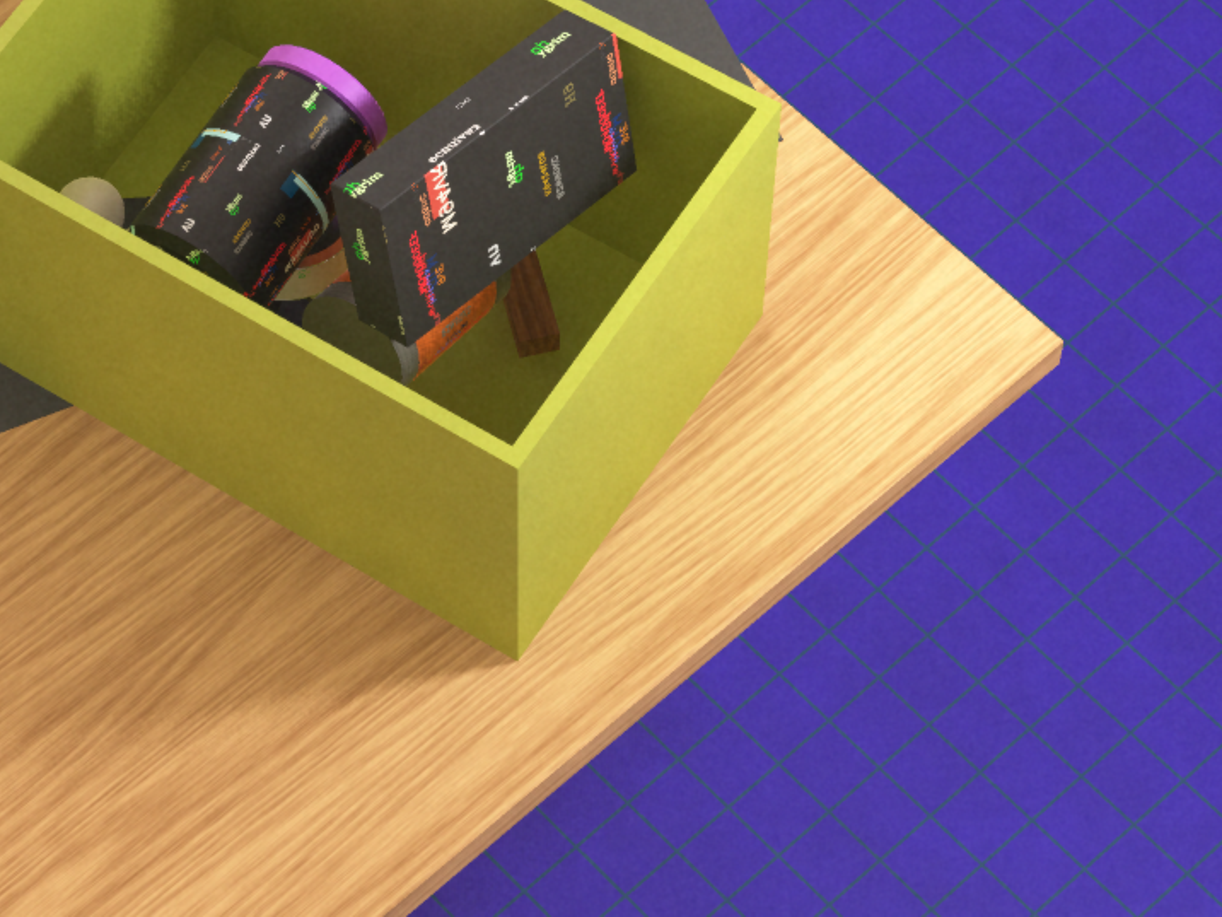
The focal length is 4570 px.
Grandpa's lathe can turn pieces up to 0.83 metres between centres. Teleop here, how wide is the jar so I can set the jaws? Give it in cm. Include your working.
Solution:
Distance from the camera ≈ 245.9 cm
Edge pixels: (204, 127), (330, 219)
Apparent span = √((330 − 204)² + (219 − 127)²) = 156 px
Actual span = distance from the camera × apparent span ÷ focal length = 245.9 × 156 ÷ 4570 = 8.4 cm
